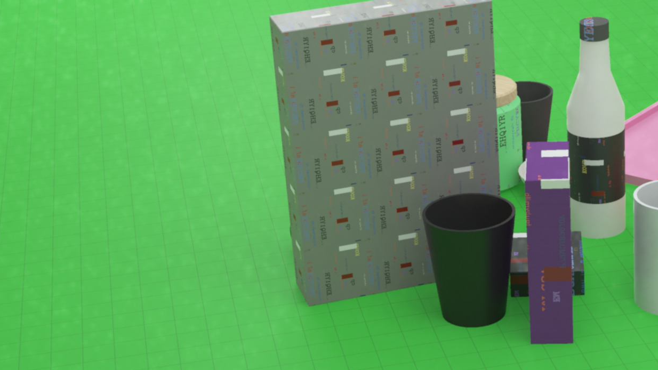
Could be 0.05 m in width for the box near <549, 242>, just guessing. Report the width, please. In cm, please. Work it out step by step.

Depth ≈ 148.3 cm
Endpoints: (526, 243), (571, 242)
Span in the image = sqrt((571 - 526)^2 + (243 - 242)^2) = 45 px
Focal length ≈ 1630 px
True span = depth * span in the image / focal length = 148.3 * 45 / 1630 = 4.1 cm
